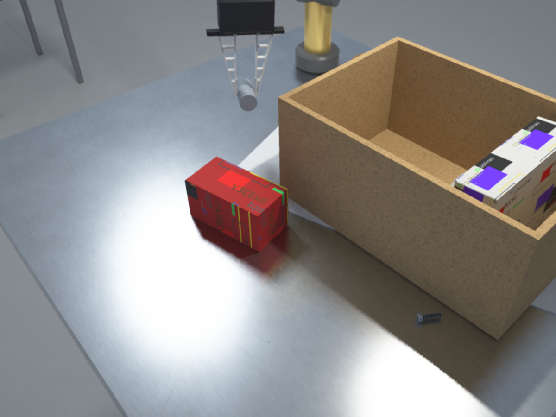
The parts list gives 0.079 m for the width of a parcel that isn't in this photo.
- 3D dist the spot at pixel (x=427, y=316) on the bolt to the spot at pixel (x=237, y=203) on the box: 0.285 m
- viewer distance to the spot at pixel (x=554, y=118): 0.764 m
